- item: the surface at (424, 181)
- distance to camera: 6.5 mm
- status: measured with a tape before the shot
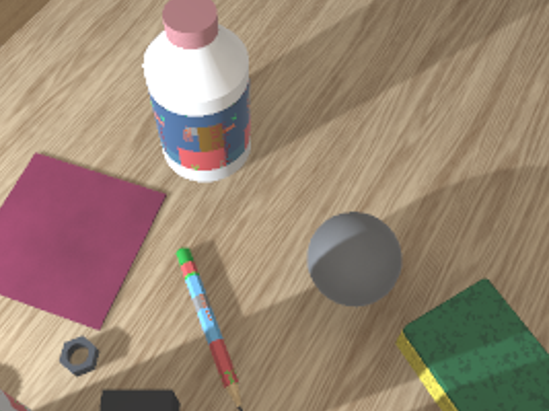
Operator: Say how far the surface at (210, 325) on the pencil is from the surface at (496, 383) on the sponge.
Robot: The distance is about 165 mm.
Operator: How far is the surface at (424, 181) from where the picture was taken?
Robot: 6.5 mm can't be right. It looks like about 456 mm.
